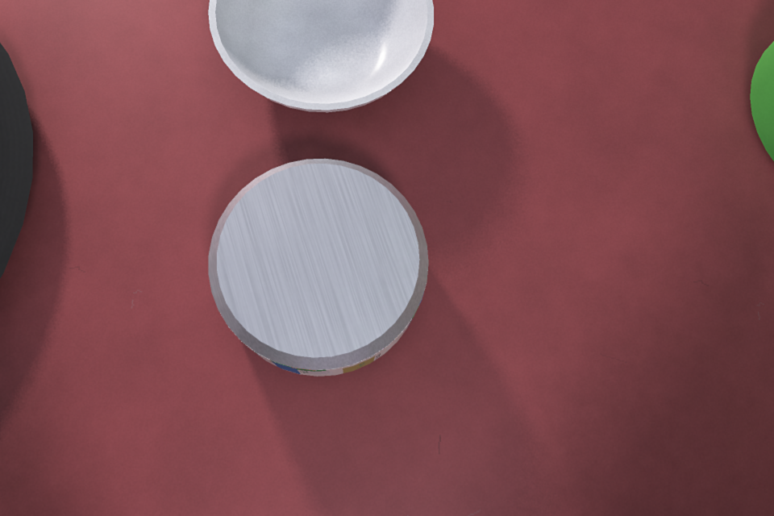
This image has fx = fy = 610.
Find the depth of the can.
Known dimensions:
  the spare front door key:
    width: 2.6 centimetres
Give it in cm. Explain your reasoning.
Real size ~ 8.4 cm
Opposite edges: (220, 217), (414, 314)
Size in pixels = sqrt((414 - 220)**2 + (314 - 217)**2) = 217 px
Depth = focal length * real size / size in pixels = 610 * 8.4 / 217 = 23.6 cm
